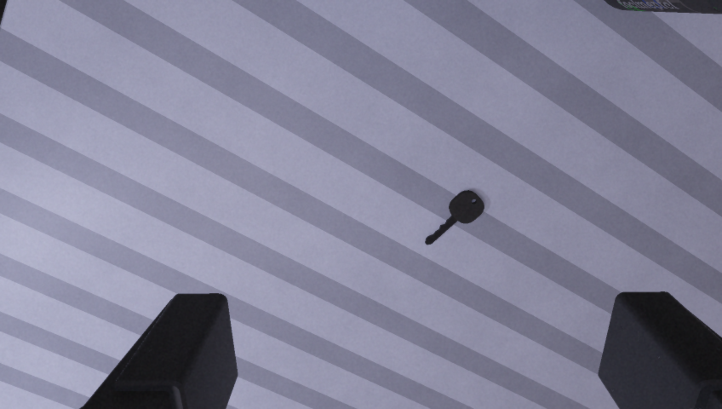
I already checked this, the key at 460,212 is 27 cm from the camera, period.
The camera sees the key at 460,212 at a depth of 27 cm.
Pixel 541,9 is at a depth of 22.9 cm.
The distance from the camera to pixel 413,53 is 23.6 cm.
